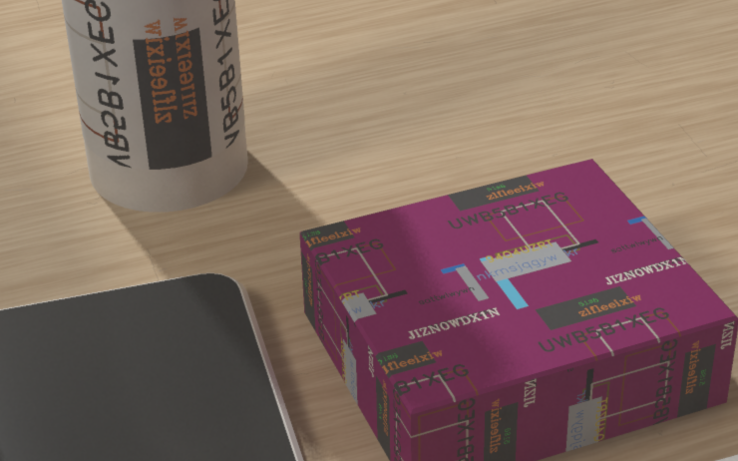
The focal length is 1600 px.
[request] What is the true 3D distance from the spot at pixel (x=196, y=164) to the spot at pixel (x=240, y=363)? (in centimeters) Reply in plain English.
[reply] 8.2 cm or so.
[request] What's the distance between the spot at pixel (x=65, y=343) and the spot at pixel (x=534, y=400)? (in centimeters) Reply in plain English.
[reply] I get 12.2 cm.
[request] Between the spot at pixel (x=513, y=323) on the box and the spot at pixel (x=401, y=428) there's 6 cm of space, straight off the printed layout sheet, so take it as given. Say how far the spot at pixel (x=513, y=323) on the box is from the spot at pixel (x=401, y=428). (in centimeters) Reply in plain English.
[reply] The answer is 6 cm.
